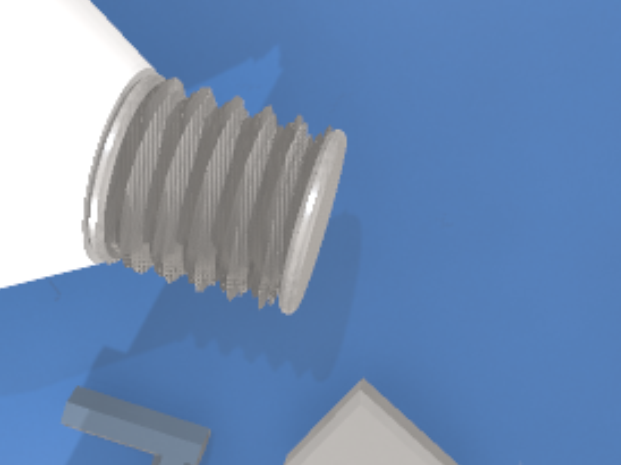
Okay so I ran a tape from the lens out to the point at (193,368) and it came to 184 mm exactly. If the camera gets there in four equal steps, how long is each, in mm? 46
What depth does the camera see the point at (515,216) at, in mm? 172
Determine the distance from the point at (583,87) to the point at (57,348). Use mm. 120
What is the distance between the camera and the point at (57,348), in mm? 187
